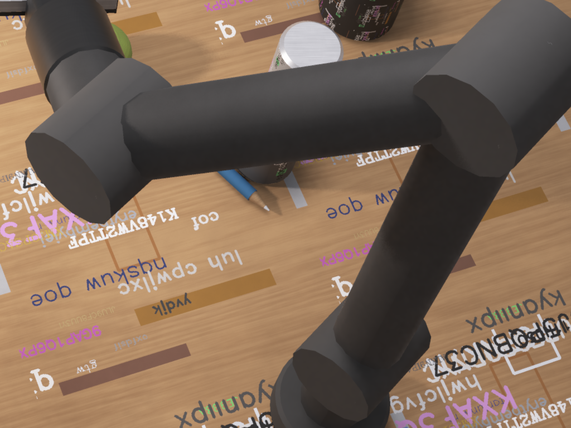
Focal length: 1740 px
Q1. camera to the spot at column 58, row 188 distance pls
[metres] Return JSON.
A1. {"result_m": 1.298}

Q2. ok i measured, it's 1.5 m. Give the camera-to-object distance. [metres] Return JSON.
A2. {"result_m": 1.5}

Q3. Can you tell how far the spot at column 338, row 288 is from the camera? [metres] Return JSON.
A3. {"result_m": 2.031}

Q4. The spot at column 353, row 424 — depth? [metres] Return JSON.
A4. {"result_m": 1.911}

